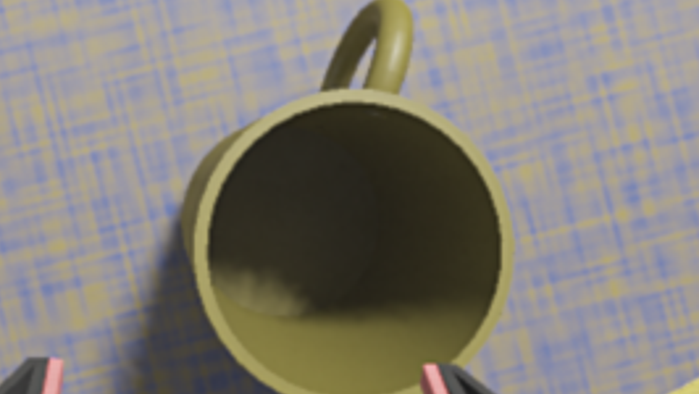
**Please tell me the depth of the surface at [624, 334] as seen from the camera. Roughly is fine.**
13 in

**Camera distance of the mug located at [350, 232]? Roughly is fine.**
12 in

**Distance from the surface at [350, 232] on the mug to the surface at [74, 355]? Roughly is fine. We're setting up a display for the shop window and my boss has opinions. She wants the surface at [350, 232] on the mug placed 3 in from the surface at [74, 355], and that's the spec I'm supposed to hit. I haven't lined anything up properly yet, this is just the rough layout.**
5 in

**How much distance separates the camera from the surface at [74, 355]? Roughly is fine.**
11 in

